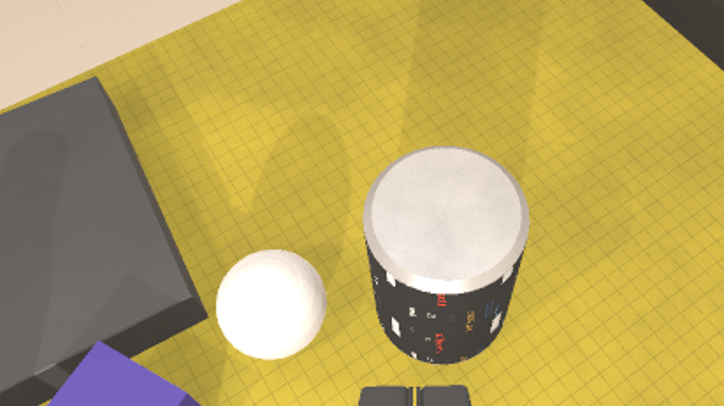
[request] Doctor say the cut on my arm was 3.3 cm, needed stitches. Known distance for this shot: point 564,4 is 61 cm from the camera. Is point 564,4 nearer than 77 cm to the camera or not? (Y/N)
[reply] Y
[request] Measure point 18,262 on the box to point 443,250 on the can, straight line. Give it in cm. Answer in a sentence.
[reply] I get 28.4 cm.
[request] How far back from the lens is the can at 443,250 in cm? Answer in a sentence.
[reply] It's 36.3 cm away.
